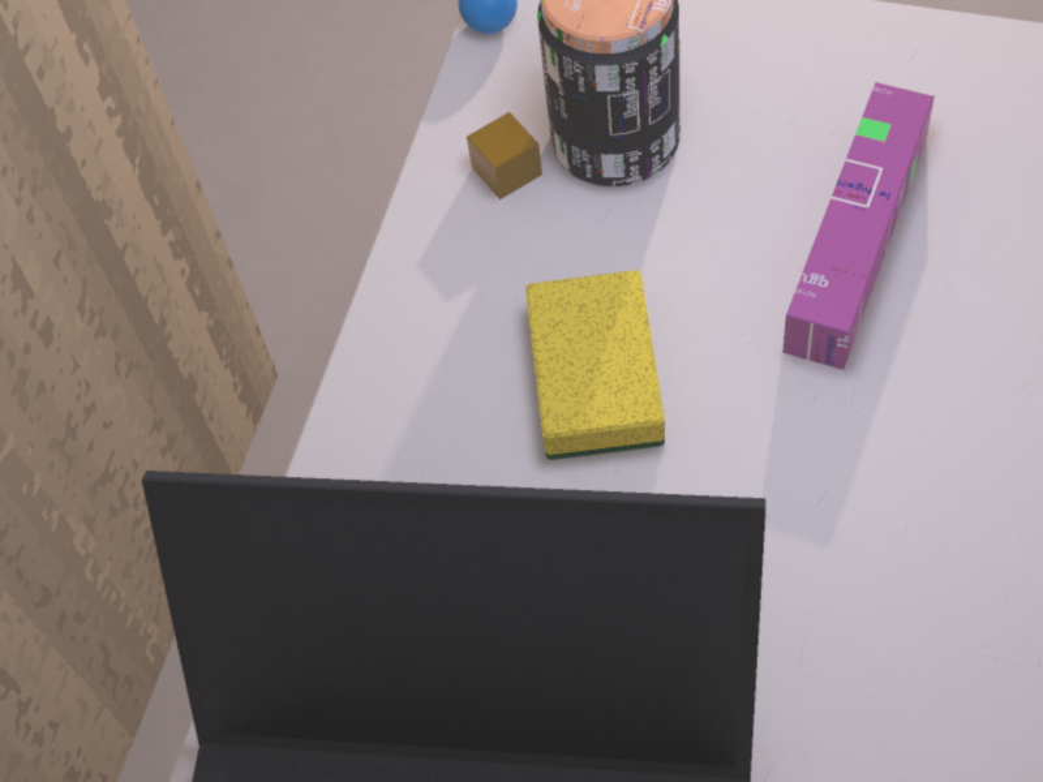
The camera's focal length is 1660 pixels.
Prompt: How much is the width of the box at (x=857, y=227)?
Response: 0.042 m

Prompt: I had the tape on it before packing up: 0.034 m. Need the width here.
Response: 0.034 m

